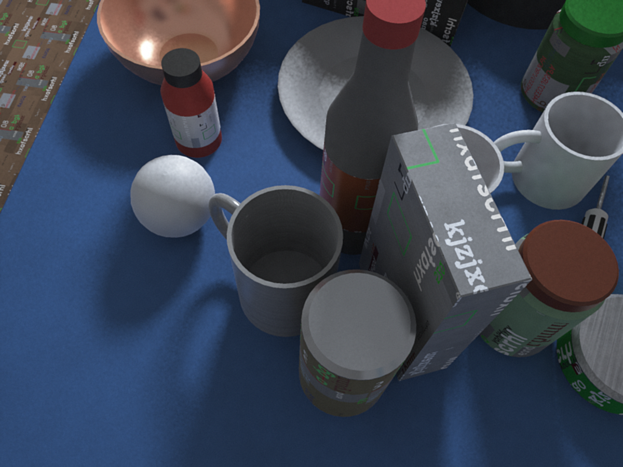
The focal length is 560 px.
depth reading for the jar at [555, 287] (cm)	34.1
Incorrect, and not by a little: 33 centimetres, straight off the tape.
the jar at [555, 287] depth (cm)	33
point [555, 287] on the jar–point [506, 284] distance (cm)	8.3
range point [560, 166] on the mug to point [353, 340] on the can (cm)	24.5
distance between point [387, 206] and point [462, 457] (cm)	18.7
